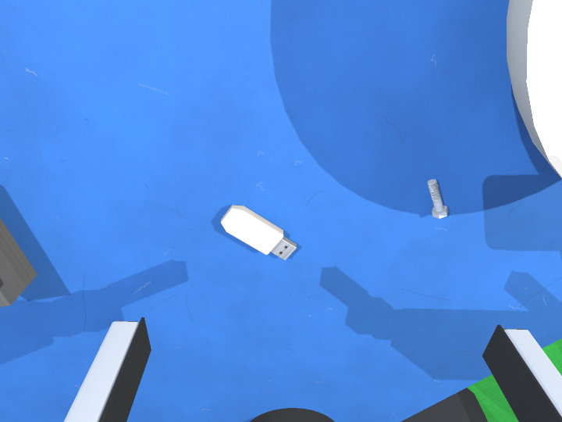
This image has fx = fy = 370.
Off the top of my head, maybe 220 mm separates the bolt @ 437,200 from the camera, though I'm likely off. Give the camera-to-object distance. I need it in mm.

209

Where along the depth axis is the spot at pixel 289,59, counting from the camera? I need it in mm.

177

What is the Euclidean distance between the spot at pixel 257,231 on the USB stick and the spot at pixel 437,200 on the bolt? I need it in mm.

105

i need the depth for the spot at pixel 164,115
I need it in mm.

190

